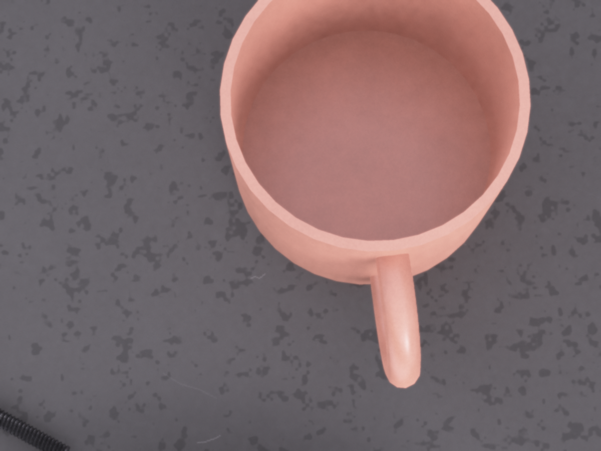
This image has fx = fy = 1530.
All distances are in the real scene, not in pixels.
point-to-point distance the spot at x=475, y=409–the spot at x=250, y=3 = 156 mm
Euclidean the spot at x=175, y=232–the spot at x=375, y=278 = 72 mm
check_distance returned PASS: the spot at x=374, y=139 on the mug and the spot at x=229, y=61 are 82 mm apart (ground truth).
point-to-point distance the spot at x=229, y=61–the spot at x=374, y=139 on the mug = 82 mm
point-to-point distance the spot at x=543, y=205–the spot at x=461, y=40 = 62 mm
